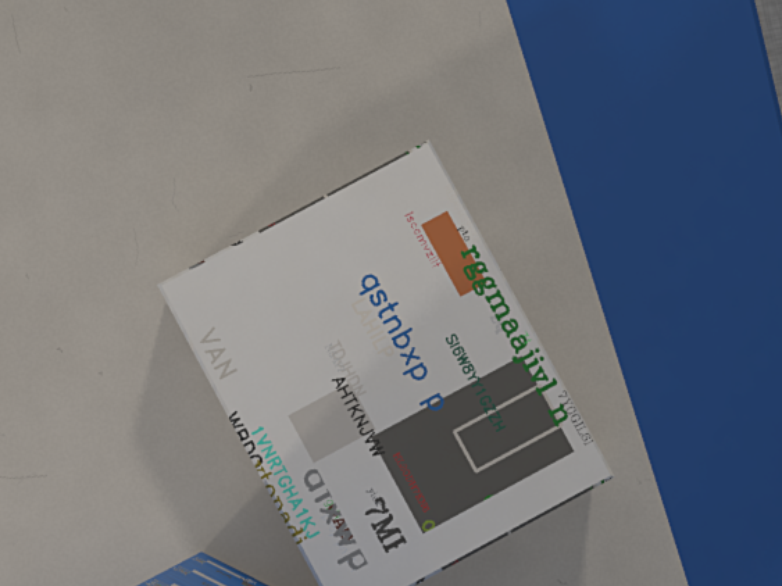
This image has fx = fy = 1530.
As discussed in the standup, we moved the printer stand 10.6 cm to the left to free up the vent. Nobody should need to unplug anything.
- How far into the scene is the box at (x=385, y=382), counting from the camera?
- 34.6 cm.
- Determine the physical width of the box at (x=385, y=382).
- 7 cm.
